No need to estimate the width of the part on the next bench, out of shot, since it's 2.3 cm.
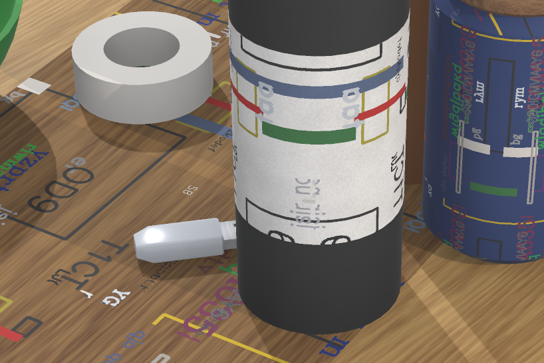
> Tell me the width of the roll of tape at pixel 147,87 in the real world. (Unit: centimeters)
5.7 cm
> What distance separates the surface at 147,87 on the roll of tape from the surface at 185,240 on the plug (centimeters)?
9.4 cm
